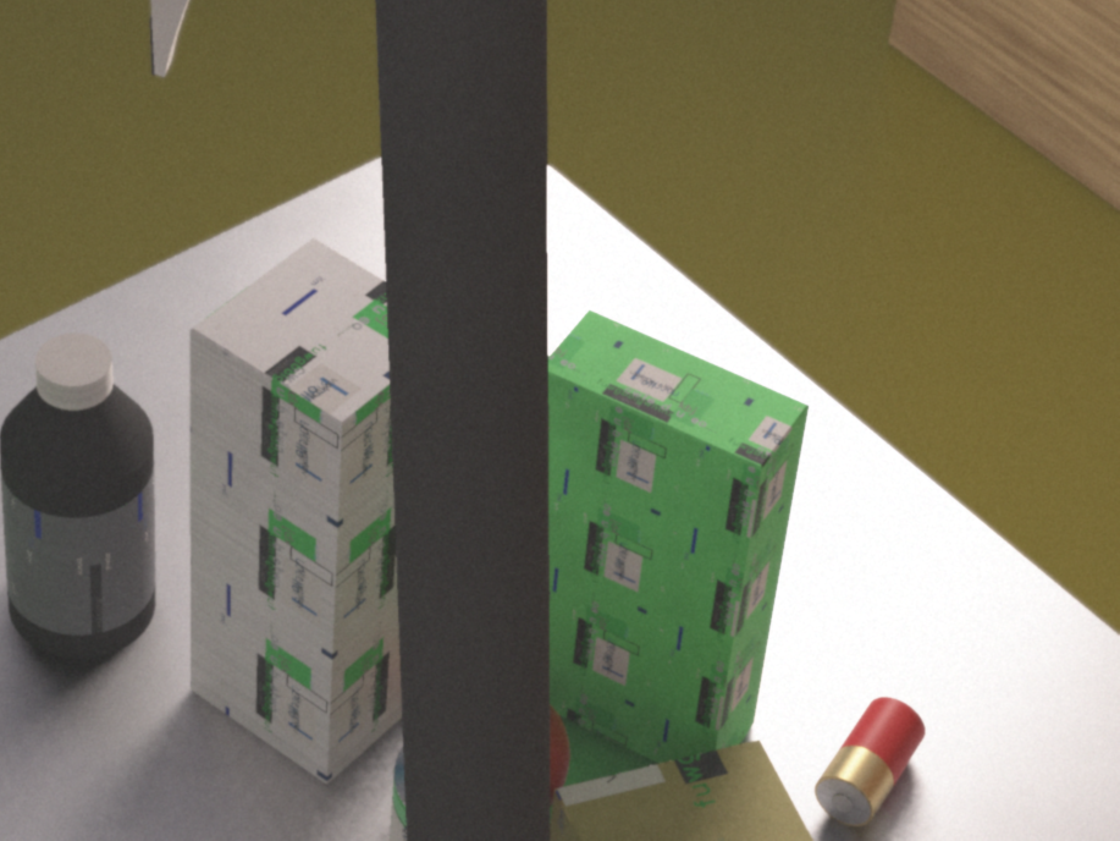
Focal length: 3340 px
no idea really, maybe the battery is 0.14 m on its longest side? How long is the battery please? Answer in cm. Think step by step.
Depth: about 133.6 cm
Edges: (833, 816), (907, 704)
Span in the image = sqrt((907 - 833)^2 + (816 - 704)^2) = 134 px
Physical span = depth * span in the image / focal length = 133.6 * 134 / 3340 = 5.4 cm
